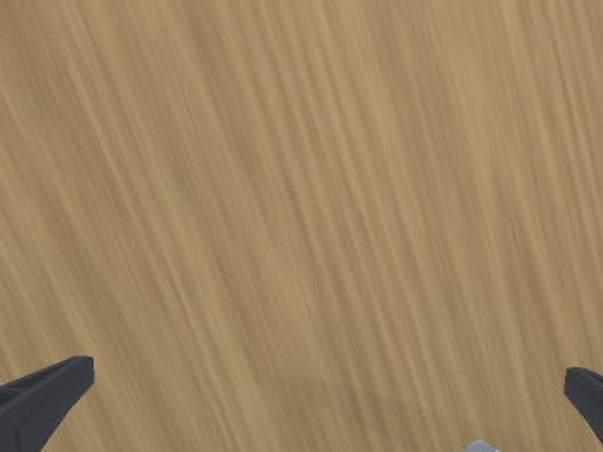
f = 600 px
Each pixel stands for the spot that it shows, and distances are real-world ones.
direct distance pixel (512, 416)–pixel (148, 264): 98 millimetres
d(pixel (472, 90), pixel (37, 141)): 99 millimetres
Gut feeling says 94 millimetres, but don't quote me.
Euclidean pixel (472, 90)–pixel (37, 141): 99 millimetres
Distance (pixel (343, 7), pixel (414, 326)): 75 millimetres
